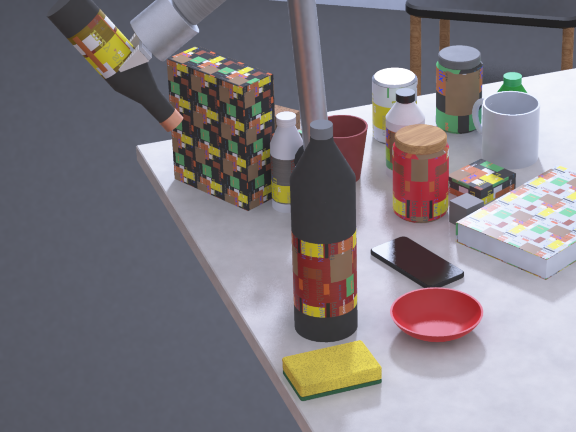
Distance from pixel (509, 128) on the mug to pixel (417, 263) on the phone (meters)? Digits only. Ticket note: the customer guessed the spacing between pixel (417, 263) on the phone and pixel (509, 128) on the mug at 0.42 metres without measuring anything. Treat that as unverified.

0.35

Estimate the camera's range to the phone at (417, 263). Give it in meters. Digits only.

2.74

